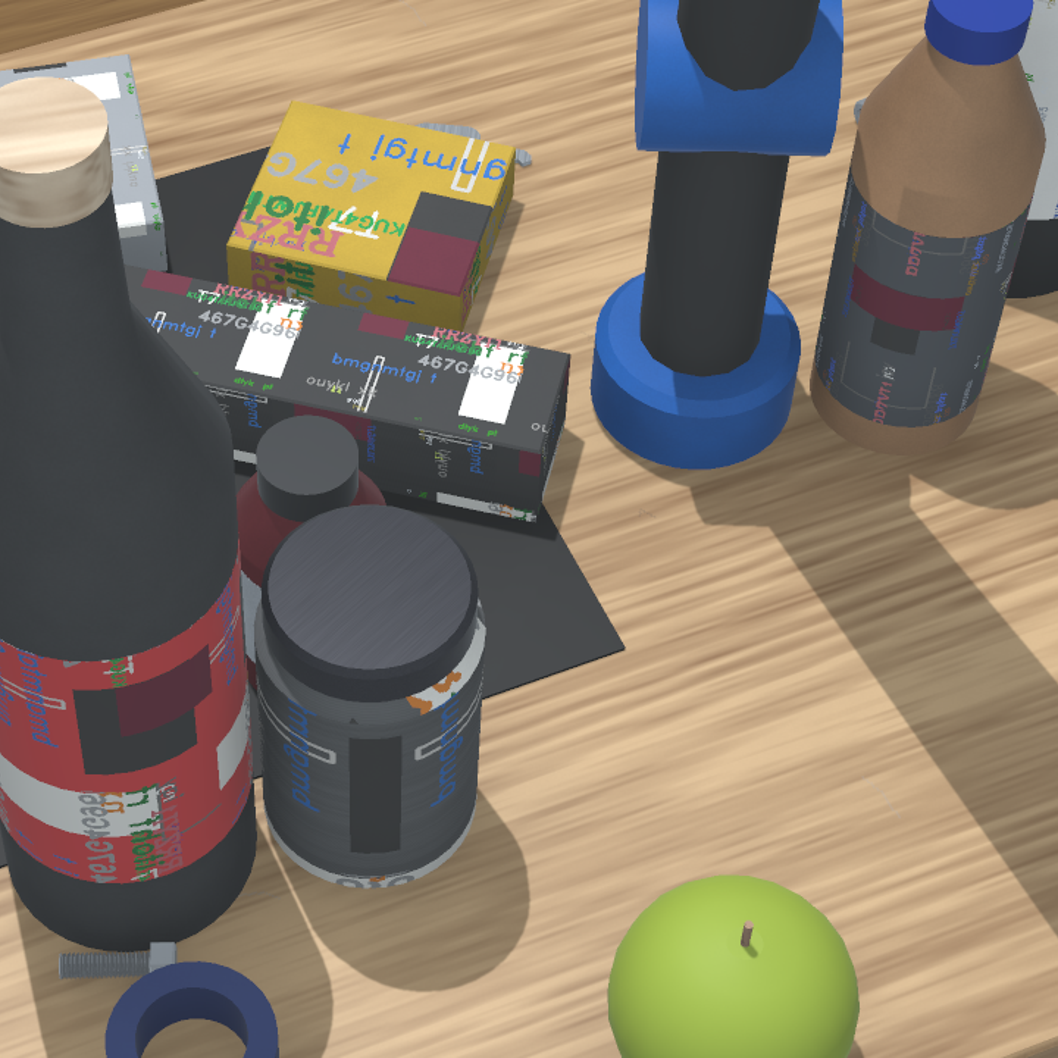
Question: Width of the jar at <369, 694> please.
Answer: about 62 mm

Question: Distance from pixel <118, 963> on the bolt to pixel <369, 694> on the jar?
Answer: about 125 mm

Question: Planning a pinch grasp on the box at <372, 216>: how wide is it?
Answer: about 88 mm

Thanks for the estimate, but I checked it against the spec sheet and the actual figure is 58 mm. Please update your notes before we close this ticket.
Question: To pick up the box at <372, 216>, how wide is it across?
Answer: 58 mm

